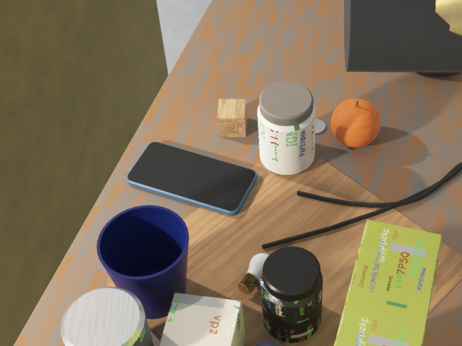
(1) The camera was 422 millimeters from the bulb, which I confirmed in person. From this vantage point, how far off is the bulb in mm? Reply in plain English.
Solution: From what you told me, 422 millimeters.
